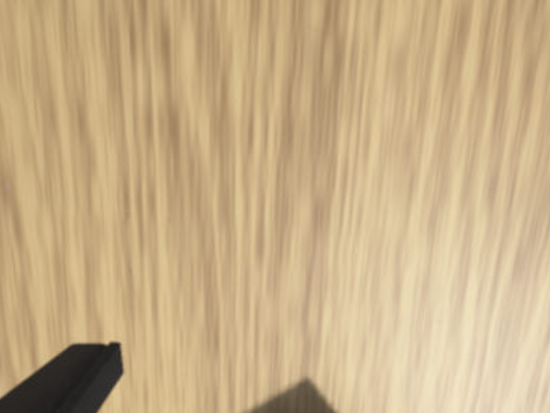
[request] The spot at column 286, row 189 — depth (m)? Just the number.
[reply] 0.212
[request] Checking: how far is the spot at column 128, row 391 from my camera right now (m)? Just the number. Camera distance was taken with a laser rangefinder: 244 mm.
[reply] 0.244
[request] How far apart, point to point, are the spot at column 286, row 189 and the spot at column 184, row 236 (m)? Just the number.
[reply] 0.037
